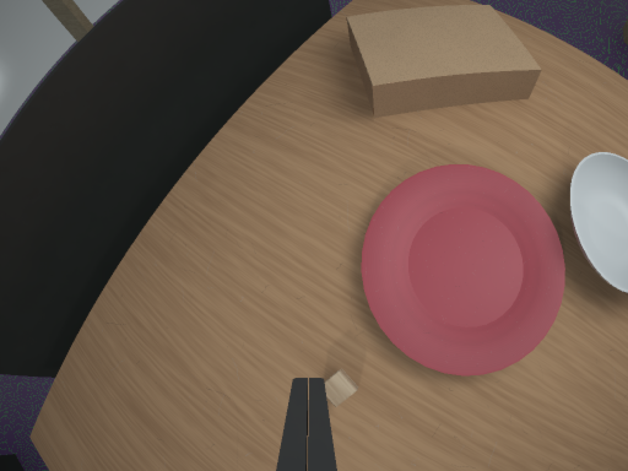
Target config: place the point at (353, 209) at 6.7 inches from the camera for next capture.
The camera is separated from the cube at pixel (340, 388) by 11.2 inches.
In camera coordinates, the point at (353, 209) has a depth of 14.7 inches.
